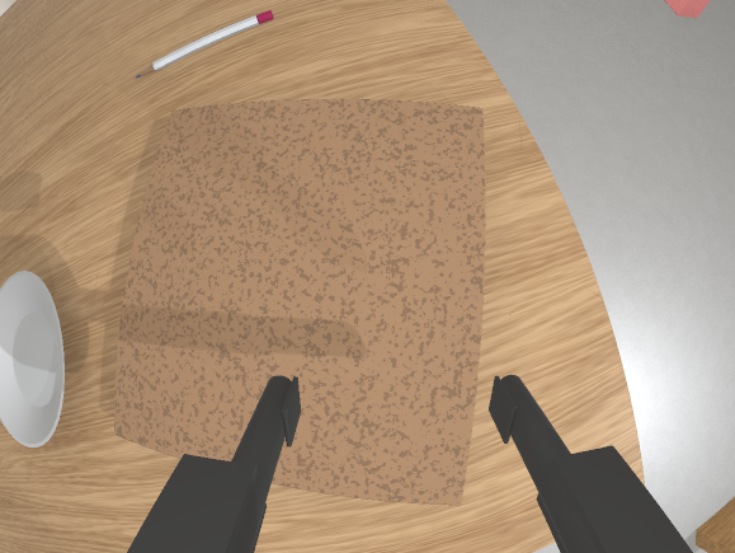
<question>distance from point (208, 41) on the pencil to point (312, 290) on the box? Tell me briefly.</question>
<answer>Estimated: 23.5 cm.</answer>
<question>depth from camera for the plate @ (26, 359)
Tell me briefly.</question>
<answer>The camera is 20.5 cm from the plate @ (26, 359).</answer>
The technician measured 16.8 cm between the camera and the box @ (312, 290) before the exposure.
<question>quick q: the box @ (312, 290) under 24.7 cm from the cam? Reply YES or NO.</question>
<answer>YES.</answer>
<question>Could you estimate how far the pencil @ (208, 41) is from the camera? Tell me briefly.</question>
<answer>The camera is 22.5 cm from the pencil @ (208, 41).</answer>
